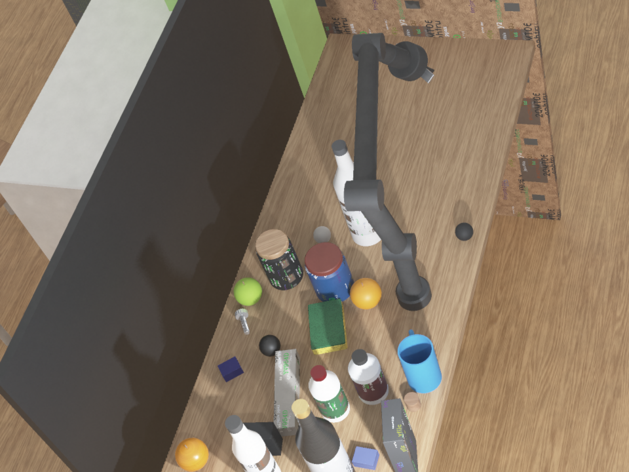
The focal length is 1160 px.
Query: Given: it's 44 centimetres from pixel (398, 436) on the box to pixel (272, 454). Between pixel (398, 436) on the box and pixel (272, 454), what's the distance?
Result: 44 centimetres
